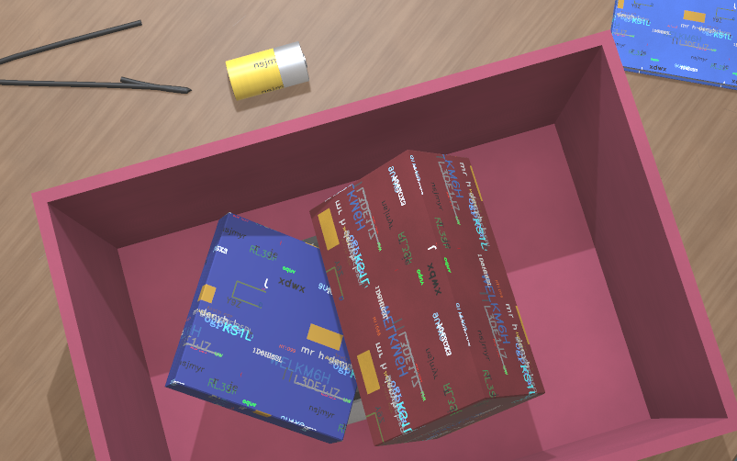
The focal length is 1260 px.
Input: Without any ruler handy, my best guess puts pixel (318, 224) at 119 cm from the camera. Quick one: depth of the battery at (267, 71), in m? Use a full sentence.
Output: The battery at (267, 71) is at a depth of 0.989 meters.
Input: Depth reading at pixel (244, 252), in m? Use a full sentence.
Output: The range from the camera to pixel (244, 252) is 0.862 meters.
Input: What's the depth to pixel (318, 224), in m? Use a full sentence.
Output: The depth at pixel (318, 224) is 0.864 meters.
